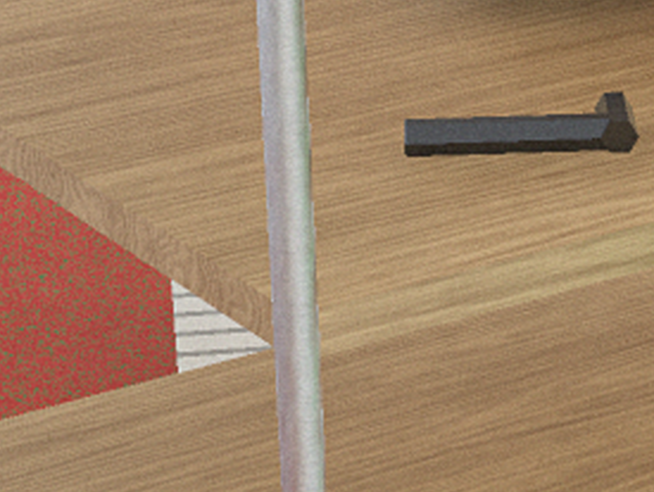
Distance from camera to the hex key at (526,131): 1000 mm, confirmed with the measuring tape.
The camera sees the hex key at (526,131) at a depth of 1000 mm.
